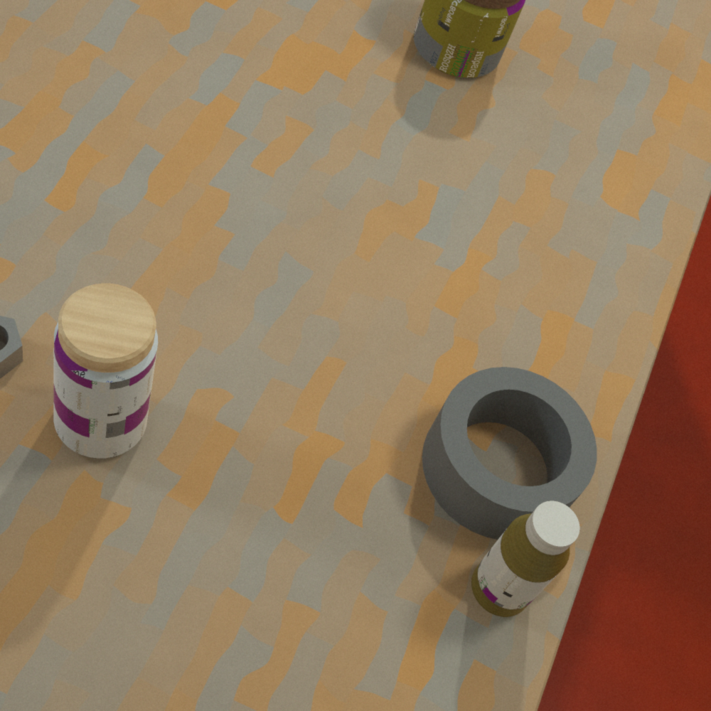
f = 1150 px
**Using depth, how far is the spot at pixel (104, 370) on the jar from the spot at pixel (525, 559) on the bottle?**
Roughly 281 mm in a straight line.

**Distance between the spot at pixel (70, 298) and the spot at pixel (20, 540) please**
I get 163 mm.

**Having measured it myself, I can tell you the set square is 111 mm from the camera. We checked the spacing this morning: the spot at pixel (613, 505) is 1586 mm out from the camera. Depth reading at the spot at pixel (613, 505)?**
1586 mm.

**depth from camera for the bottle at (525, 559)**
That's 675 mm.

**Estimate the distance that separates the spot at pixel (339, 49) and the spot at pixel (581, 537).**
I get 468 mm.

